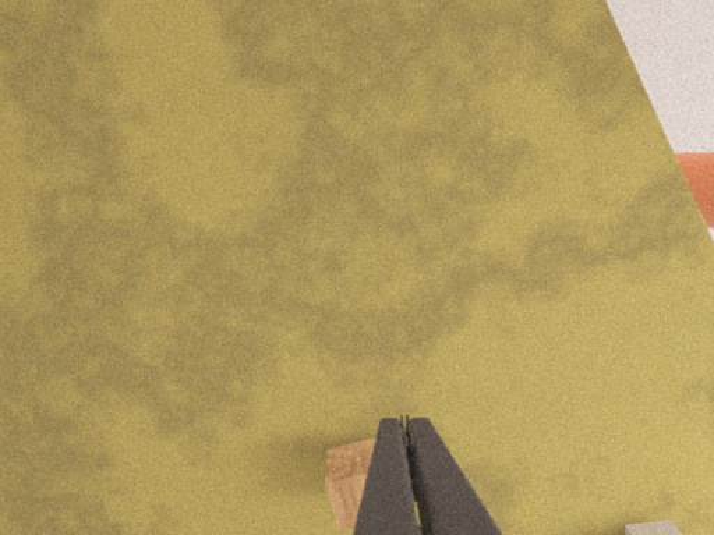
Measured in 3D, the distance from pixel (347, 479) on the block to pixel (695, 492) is 7.1 inches.
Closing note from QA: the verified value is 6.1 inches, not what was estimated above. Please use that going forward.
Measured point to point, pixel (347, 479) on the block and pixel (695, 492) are 6.1 inches apart.
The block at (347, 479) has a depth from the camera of 7.3 inches.
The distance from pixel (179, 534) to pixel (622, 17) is 33.8 inches.
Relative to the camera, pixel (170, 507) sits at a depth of 8.3 inches.
